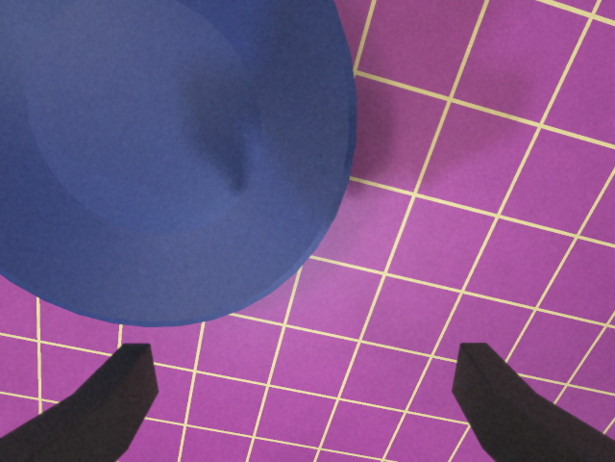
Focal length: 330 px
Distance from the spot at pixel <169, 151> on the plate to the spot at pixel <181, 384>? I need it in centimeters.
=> 13.4 centimetres
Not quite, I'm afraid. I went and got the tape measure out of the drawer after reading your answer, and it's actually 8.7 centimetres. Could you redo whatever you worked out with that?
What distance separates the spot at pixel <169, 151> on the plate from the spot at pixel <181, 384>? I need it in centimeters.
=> 8.7 centimetres
